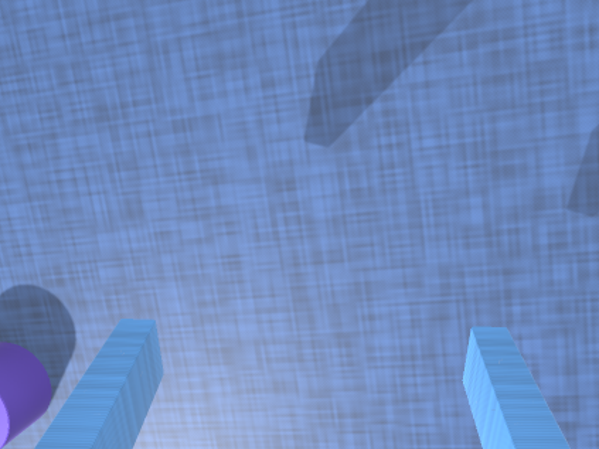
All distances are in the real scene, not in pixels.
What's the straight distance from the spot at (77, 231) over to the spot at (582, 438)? The straight-line distance between the spot at (77, 231) and the spot at (582, 438) is 18.1 cm.
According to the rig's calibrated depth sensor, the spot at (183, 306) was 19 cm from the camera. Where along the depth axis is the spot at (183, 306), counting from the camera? Measured from the camera, the spot at (183, 306) is 19 cm away.
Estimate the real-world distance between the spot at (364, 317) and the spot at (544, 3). The straight-line distance between the spot at (364, 317) and the spot at (544, 3) is 10.8 cm.
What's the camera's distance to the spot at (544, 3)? The distance from the camera to the spot at (544, 3) is 14.5 cm.
